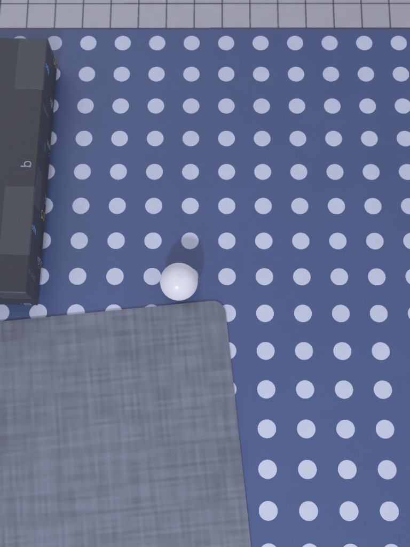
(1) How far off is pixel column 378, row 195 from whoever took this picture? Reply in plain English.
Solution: 55.6cm or so.
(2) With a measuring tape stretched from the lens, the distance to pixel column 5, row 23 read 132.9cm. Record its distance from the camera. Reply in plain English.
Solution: No need to estimate: it's 132.9cm.
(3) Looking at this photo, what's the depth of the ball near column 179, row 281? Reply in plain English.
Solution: That's 51.6cm.
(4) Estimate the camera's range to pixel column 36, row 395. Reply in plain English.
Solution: 52cm from the camera.
